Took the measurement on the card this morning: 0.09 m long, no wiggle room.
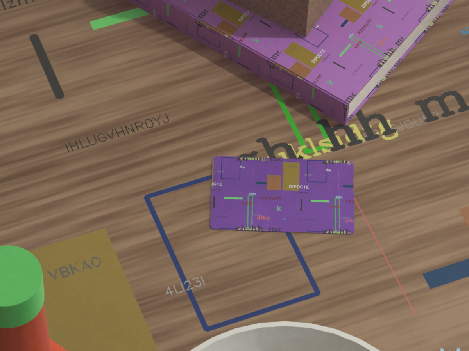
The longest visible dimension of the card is 0.09 m.
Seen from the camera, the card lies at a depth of 1.32 m.
